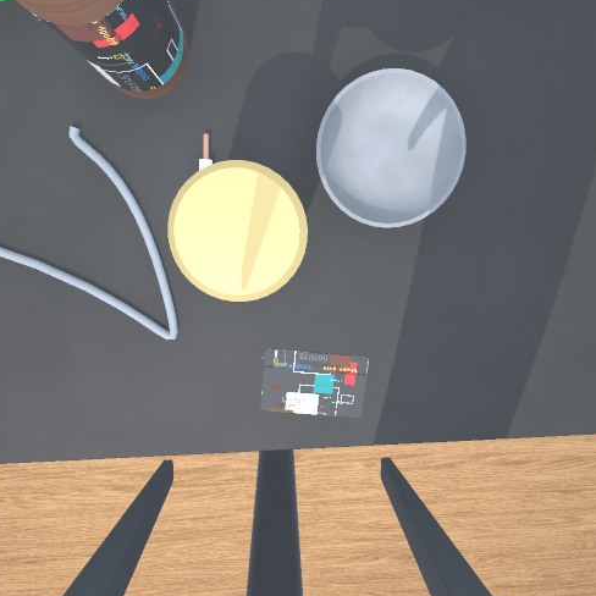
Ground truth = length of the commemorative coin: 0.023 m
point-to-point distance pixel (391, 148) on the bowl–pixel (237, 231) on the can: 0.167 m
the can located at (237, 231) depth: 0.18 m
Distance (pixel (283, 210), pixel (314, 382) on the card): 0.182 m
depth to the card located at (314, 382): 0.323 m
